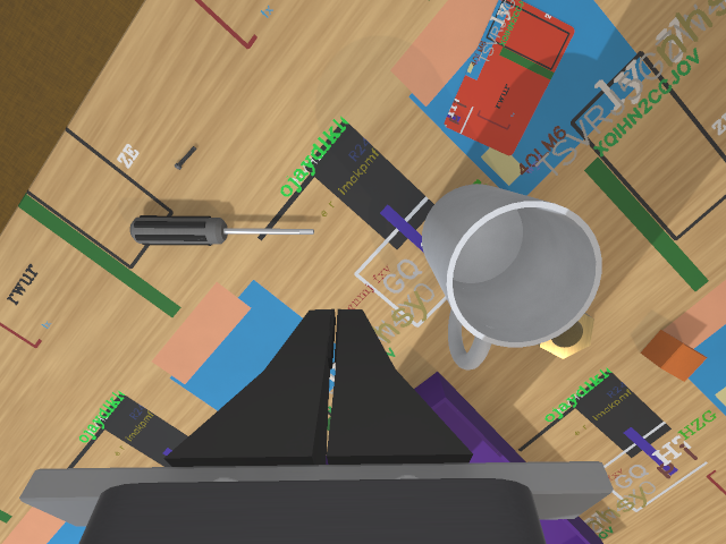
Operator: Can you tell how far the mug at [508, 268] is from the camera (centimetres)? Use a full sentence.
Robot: The z-distance from the camera to the mug at [508, 268] is 28.6 centimeters.
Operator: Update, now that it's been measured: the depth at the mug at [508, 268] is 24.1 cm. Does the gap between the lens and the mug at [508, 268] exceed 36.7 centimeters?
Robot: Nope
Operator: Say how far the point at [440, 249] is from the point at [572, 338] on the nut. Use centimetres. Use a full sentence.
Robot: In the real scene, the point at [572, 338] on the nut and the point at [440, 249] are separated by 13.4 centimeters, point to point.
